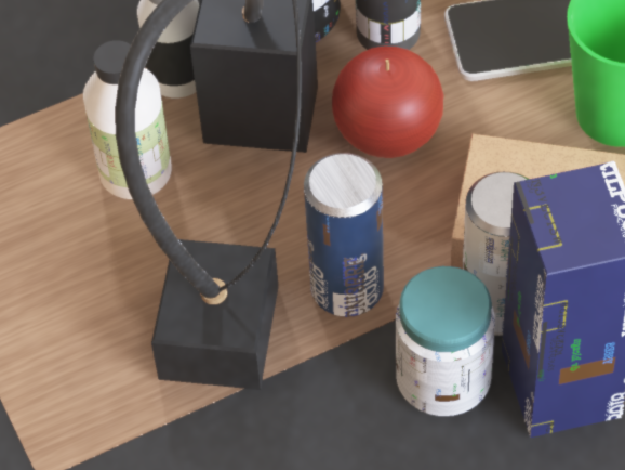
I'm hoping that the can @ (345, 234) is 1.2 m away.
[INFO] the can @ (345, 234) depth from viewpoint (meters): 1.4
